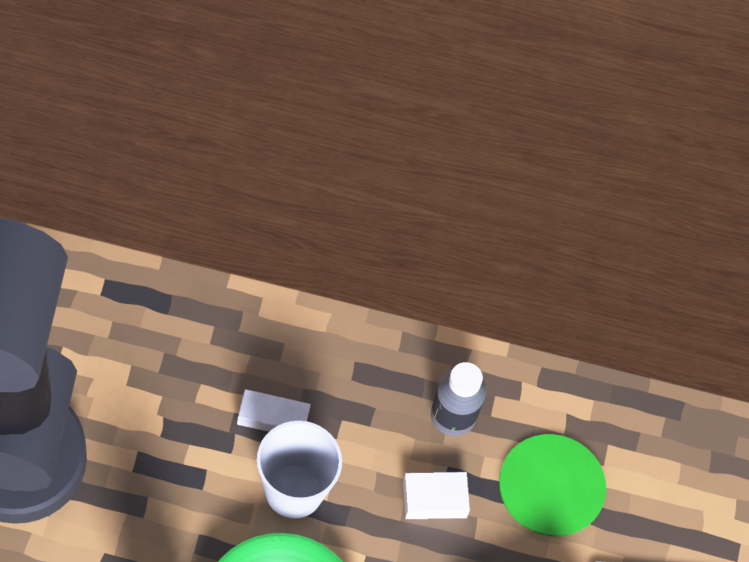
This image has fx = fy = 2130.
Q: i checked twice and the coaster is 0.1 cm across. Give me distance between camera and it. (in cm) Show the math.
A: 0.1 cm can't be right, so I'll go by the picture.
Real size ~ 10.3 cm
Endpoints: (504, 461), (600, 509)
Size in the image = sqrt((600 - 504)**2 + (509 - 461)**2) = 107 px
Depth = focal length * real size / size in the image = 2130 * 10.3 / 107 = 205.0 cm
